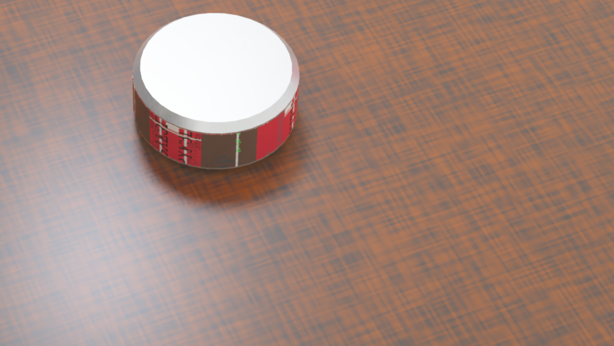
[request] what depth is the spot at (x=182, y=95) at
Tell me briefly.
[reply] I'd estimate 37.2 inches.
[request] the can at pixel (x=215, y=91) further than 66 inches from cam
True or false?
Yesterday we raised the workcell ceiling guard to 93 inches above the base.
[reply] false
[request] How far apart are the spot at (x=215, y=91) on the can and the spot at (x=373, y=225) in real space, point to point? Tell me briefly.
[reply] It's about 4.1 inches.
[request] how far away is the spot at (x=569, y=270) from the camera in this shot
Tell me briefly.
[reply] The depth is 36.6 inches.
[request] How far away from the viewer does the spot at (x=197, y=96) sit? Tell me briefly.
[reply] It's roughly 37.2 inches from the lens.
